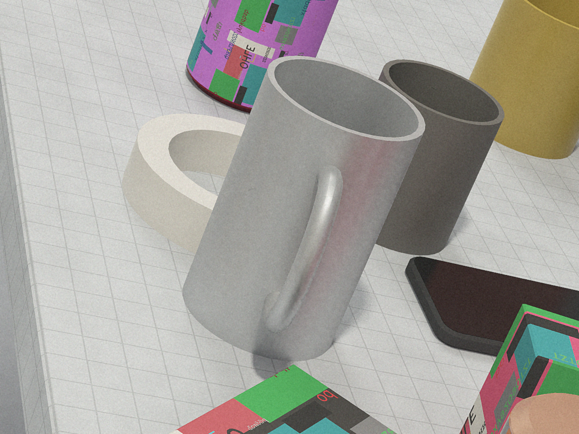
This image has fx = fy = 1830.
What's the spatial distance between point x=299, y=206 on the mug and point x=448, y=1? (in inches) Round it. 23in
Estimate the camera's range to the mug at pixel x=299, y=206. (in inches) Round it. 29in
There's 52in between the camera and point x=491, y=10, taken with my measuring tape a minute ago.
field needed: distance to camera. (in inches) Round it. 52in
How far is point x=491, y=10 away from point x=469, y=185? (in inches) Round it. 17in
